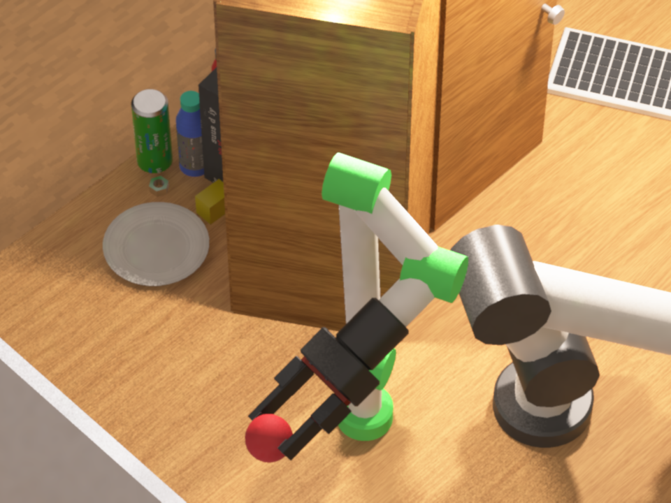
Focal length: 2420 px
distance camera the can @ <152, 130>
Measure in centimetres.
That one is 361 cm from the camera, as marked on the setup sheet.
361 cm
